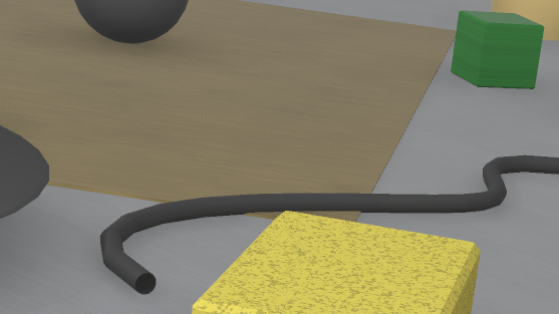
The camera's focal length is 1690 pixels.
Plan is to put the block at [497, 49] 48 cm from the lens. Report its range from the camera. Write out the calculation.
True size ≈ 4.2 cm
Endpoints: (455, 44), (539, 56)
Size in the image = √((539 - 455)² + (56 - 44)²) = 85 px
Depth = focal length × true size / size in the image = 1690 × 4.2 / 85 = 83.5 cm
